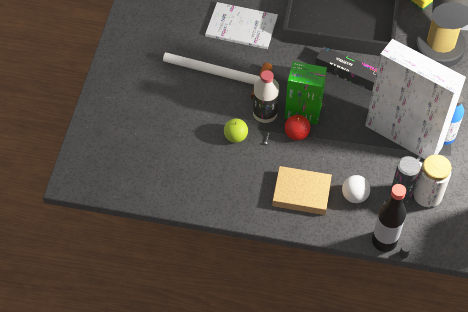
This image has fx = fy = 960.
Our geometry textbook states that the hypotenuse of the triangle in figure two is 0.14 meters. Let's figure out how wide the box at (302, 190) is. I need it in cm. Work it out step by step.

Distance ≈ 230.3 cm
Endpoints: (275, 186), (328, 194)
Span in the image = √((328 - 275)² + (194 - 186)²) = 54 px
Physical span = distance · span in the image / focal length = 230.3 · 54 / 960 = 13.0 cm
